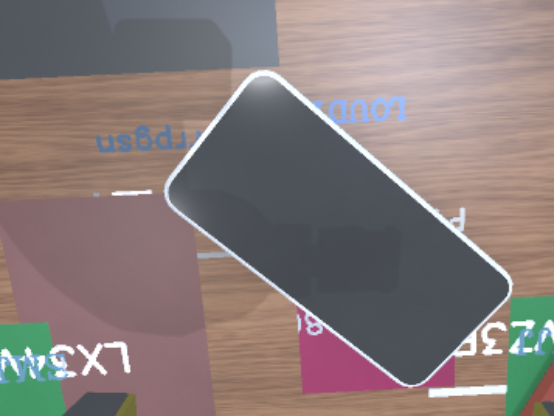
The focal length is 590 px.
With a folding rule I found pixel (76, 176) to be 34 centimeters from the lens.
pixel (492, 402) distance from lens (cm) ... 36
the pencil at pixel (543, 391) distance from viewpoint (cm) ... 34
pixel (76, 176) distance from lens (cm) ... 34
